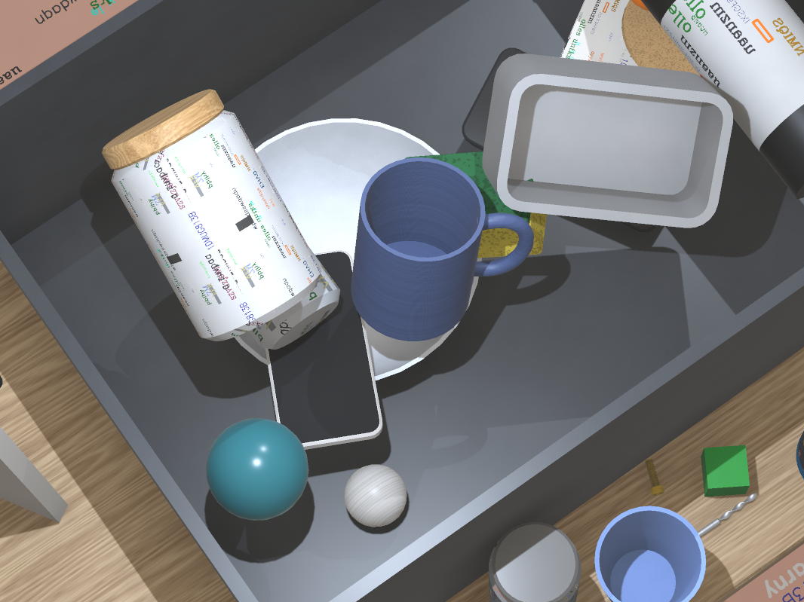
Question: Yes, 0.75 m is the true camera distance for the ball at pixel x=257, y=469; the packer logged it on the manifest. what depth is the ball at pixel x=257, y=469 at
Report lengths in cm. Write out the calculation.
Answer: Depth = 75.0 cm, as given
So the depth is 75.0 cm.
